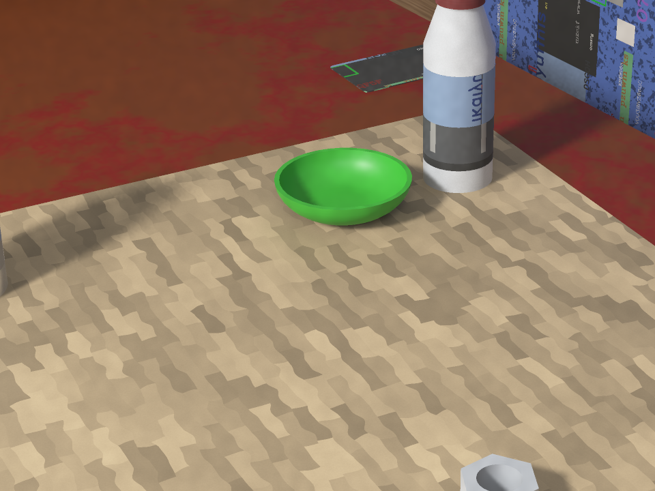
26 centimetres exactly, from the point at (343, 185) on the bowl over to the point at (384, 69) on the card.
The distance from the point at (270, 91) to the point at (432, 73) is 27.3 centimetres.
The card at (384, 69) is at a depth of 158.2 centimetres.
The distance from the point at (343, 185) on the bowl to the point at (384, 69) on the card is 26 centimetres.
